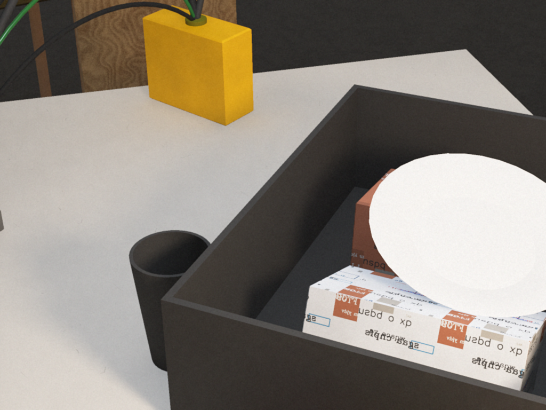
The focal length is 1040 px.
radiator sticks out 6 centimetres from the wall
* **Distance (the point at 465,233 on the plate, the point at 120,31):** 137 centimetres
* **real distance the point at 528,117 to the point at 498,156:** 5 centimetres
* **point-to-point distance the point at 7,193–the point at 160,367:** 35 centimetres
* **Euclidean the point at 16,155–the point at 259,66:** 176 centimetres
